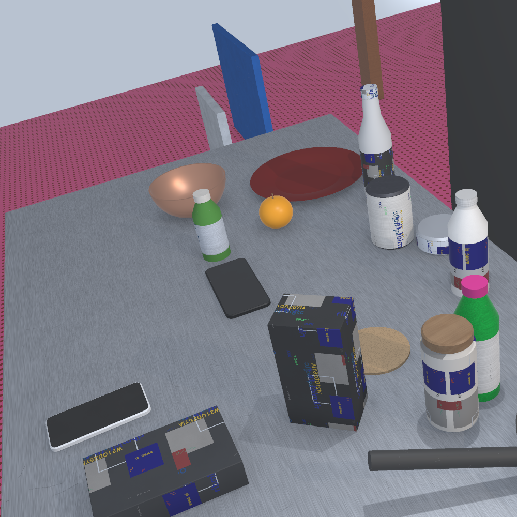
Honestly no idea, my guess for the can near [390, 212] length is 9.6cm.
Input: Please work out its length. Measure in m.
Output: 0.125 meters
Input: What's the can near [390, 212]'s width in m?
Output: 0.072 meters
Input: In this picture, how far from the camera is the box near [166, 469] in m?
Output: 0.86 meters
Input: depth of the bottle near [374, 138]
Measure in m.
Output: 1.287 meters
